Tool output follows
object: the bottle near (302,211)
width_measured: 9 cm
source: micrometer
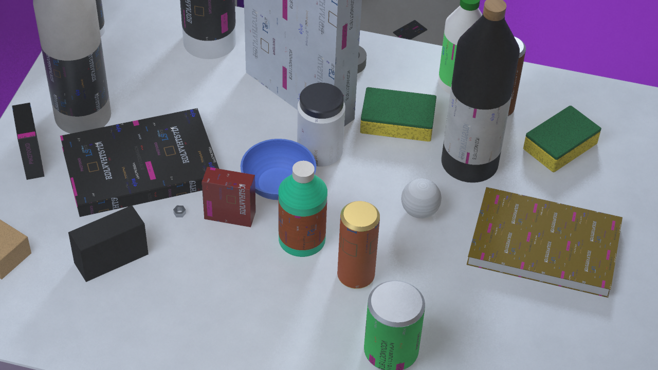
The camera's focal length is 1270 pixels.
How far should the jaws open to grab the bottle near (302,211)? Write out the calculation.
Physical size ≈ 9.0 cm, as given
There's nothing to calculate: the width is 9.0 cm.
